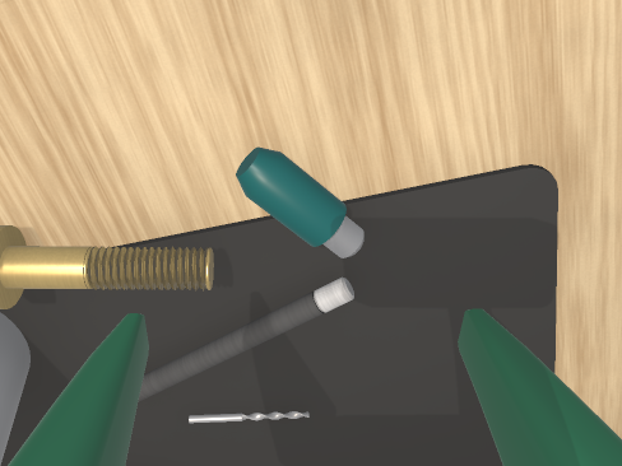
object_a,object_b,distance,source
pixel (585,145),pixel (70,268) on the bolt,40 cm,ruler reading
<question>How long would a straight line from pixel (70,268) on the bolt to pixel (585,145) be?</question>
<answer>40 cm</answer>
